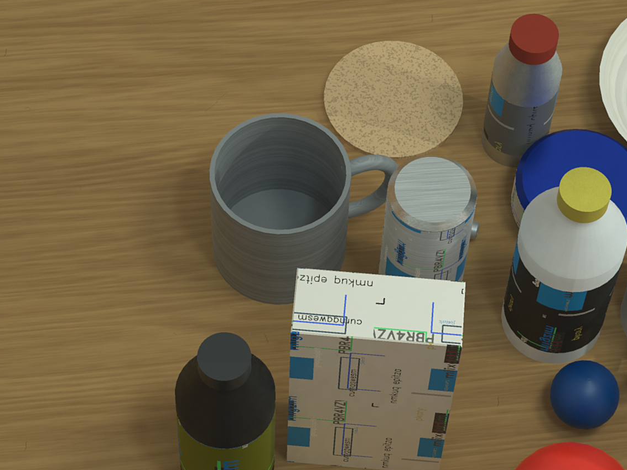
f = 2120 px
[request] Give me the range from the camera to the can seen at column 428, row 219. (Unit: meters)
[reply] ~1.235 metres
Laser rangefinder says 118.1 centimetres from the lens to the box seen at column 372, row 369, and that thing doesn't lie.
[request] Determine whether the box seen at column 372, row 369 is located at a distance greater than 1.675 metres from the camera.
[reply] no
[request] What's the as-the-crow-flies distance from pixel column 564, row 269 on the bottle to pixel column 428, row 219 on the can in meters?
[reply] ~0.086 metres
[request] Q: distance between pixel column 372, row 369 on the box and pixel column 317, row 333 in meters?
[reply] ~0.049 metres
